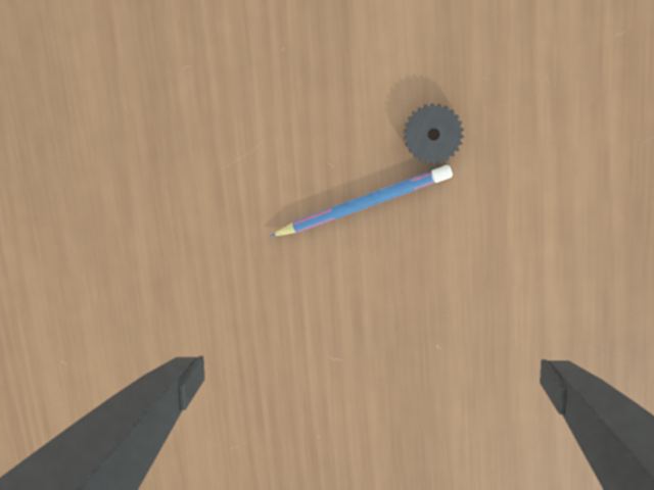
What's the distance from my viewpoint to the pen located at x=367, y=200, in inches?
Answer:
13.6
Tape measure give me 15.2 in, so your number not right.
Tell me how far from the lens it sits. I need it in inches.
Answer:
15.2
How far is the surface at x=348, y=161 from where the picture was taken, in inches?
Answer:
15.4
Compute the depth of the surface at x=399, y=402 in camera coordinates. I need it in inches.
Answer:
16.6
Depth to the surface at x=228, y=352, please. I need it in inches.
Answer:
16.9
